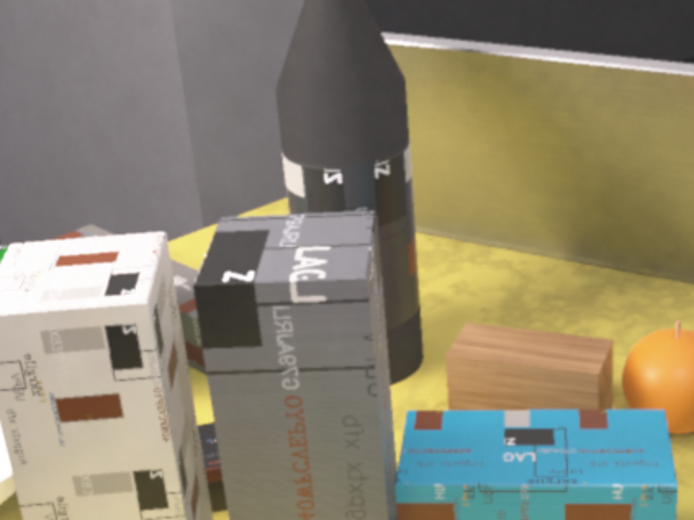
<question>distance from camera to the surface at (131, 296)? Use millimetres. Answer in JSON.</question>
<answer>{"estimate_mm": 526}</answer>
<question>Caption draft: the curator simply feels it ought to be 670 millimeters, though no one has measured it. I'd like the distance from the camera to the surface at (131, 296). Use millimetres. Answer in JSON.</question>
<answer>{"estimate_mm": 526}</answer>
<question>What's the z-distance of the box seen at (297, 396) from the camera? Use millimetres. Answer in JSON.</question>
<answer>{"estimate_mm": 537}</answer>
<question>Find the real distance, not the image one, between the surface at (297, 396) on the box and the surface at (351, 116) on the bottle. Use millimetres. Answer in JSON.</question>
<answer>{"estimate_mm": 225}</answer>
